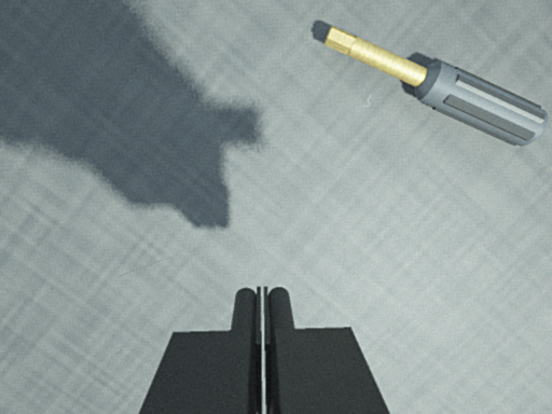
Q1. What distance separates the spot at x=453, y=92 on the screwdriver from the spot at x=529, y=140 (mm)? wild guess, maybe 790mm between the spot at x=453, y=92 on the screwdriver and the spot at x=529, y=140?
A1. 37

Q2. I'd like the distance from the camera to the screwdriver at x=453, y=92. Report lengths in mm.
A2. 134

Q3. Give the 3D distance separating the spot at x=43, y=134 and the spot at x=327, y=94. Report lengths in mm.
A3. 117

